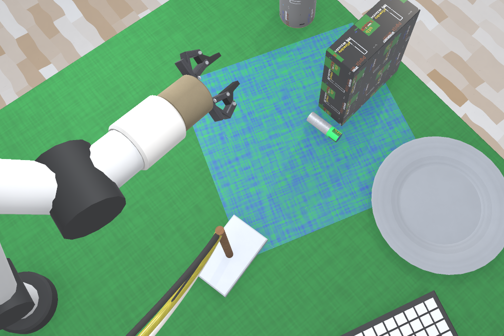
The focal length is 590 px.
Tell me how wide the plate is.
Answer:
25.2 cm.
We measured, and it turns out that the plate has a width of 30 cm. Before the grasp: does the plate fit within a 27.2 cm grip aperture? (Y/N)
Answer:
N.
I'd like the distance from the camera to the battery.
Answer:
129.9 cm.
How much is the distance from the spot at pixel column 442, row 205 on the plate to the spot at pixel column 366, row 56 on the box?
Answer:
38 cm.
